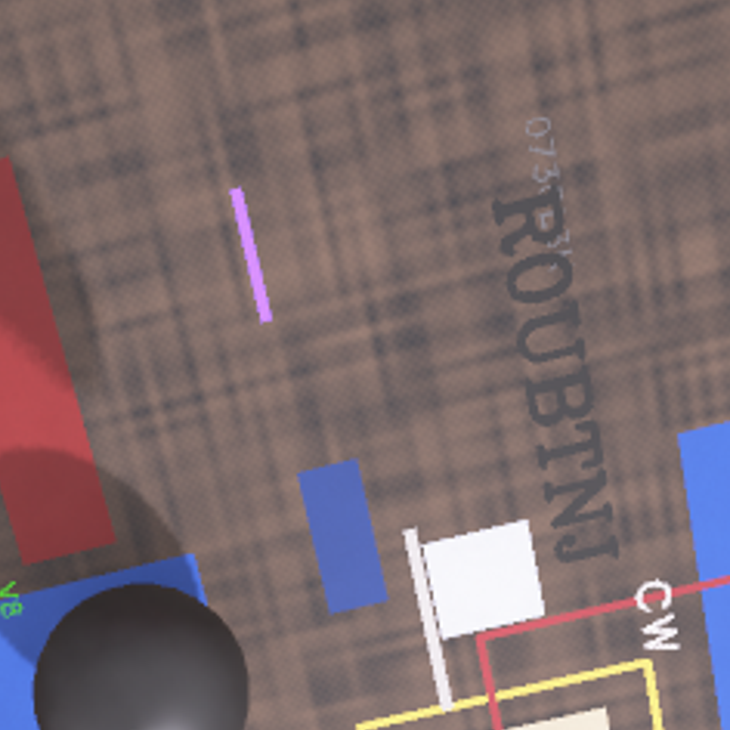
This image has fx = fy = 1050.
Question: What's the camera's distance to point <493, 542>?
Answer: Estimated at 209 millimeters.

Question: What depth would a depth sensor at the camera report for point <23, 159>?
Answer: Point <23, 159> sits about 192 millimeters away.

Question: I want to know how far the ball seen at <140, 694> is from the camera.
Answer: Around 162 millimeters.

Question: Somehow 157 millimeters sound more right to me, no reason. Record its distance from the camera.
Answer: The ball seen at <140, 694> sits about 162 millimeters away.

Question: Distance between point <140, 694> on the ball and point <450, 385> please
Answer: Around 83 millimeters.

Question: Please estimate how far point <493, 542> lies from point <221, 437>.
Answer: Around 57 millimeters.

